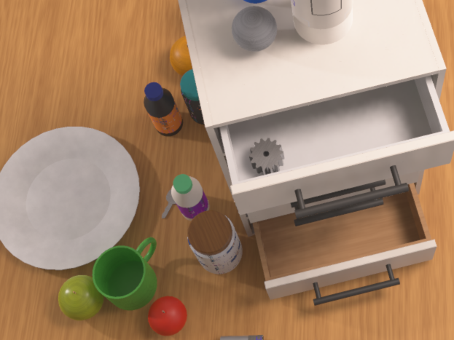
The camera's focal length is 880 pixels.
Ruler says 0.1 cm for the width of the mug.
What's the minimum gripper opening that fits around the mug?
I think there's been a mix-up: it looks like 0.1 metres, not 0.1 cm.
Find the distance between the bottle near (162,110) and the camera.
1.51 metres.
